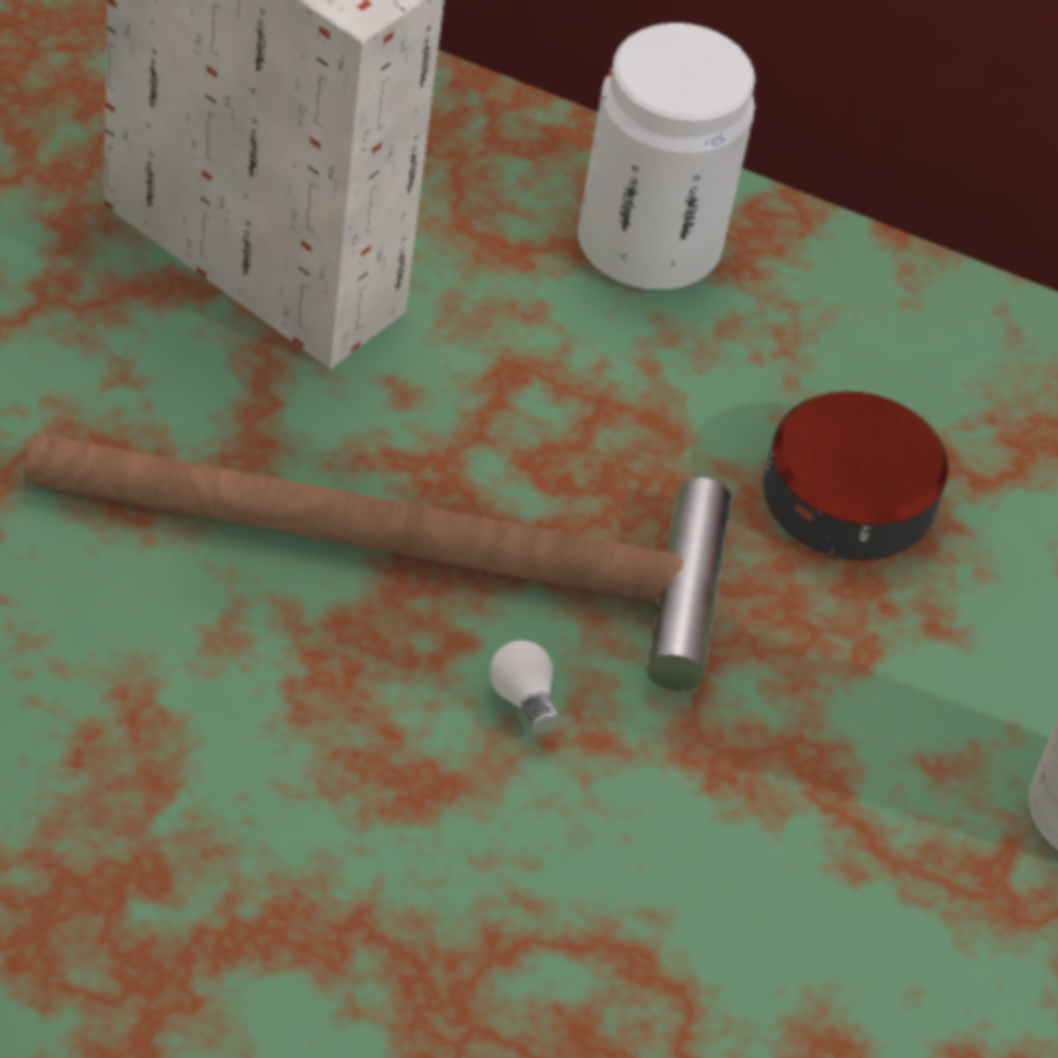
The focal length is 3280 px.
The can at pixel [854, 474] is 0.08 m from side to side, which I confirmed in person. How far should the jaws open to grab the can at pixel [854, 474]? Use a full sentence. The can at pixel [854, 474] has a width of 0.08 m.
